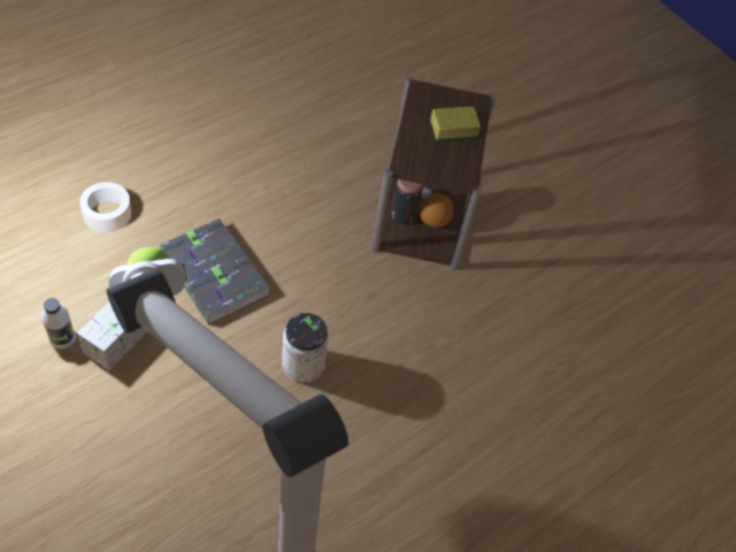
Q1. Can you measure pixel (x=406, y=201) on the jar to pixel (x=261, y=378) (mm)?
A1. 935 mm

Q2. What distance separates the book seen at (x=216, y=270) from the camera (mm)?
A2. 1969 mm

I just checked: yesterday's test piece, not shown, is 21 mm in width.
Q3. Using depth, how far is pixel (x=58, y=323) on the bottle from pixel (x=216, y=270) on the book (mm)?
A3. 347 mm

